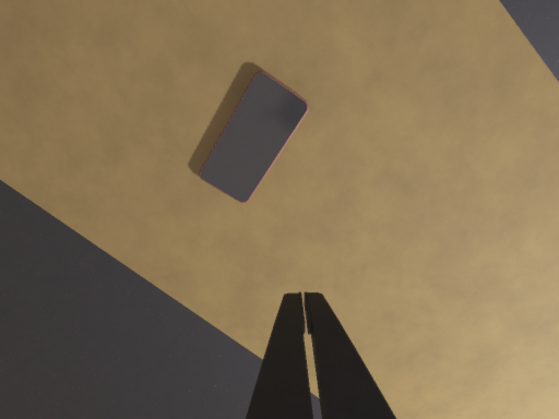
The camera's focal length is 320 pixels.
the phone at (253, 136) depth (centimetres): 36.2
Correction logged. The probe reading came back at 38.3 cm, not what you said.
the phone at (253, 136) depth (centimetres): 38.3
